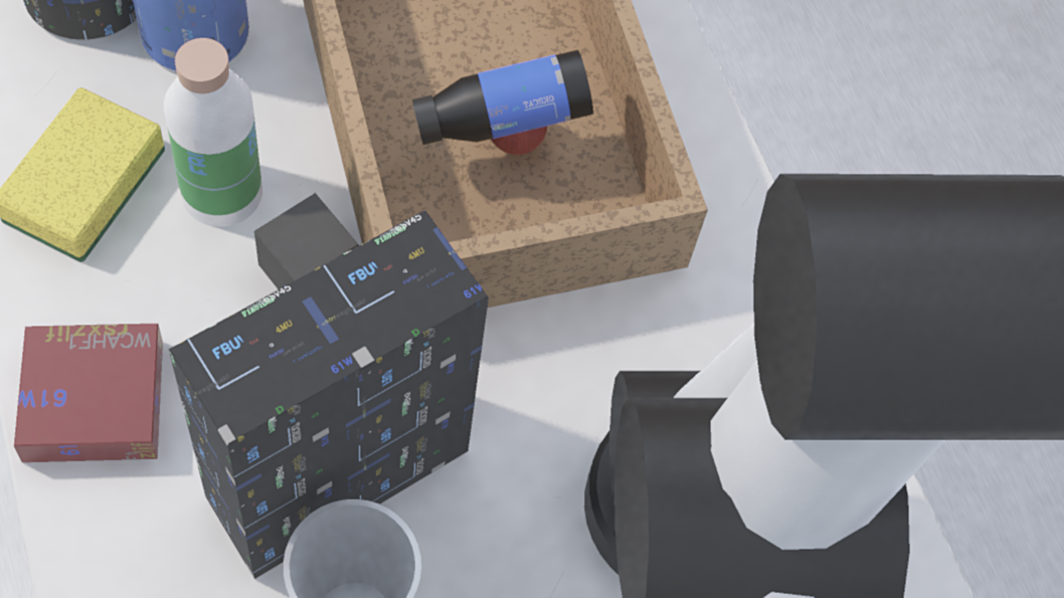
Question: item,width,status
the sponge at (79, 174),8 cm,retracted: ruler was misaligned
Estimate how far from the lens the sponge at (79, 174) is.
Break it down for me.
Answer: Physical size ≈ 6.9 cm
Opposite edges: (36, 141), (124, 205)
Size in pixels = sqrt((124 - 36)^2 + (205 - 141)^2) = 109 px
Focal length ≈ 1680 px
Depth = focal length * physical size / size in pixels = 1680 * 6.9 / 109 = 106.3 cm
